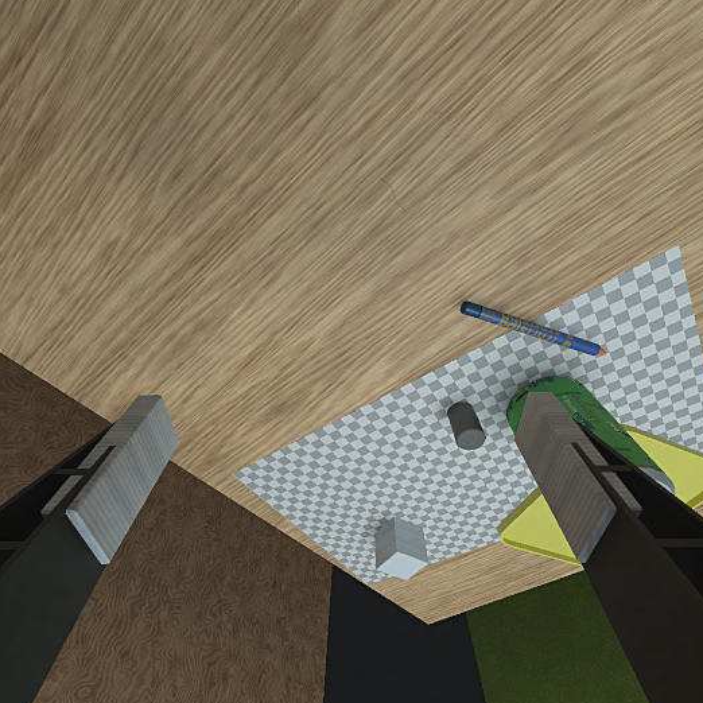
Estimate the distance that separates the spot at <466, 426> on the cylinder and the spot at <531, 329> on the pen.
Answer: 9.6 cm
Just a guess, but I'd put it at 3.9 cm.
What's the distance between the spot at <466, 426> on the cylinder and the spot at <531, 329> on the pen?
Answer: 9.6 cm
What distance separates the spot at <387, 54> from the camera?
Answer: 20.1 cm
